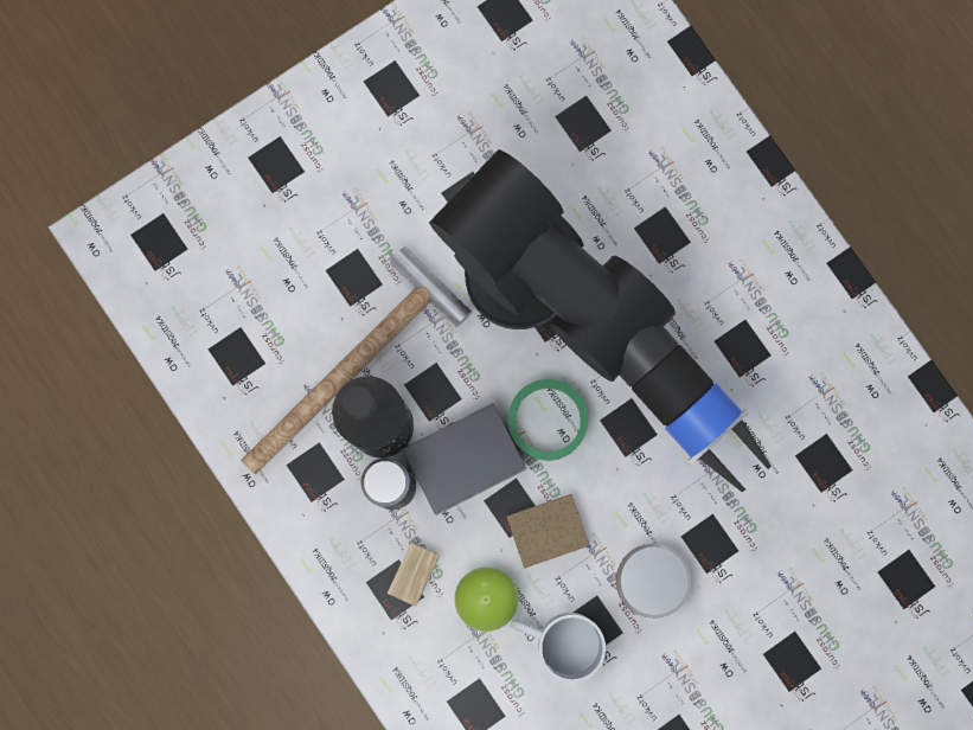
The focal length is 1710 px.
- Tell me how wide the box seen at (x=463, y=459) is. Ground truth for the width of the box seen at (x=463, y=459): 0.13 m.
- 0.13 m
